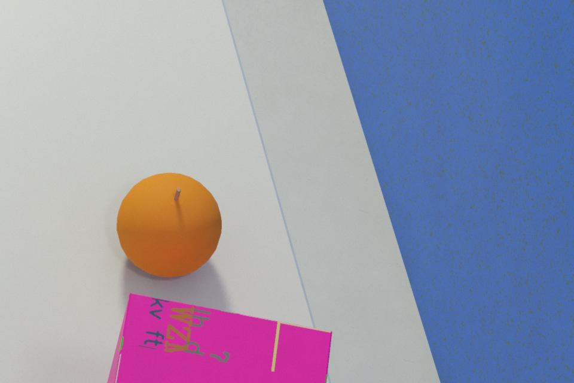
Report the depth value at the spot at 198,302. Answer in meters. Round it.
1.33 m
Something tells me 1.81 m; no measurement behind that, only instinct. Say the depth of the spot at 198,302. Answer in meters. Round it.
1.33 m
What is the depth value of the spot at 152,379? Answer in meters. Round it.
1.11 m
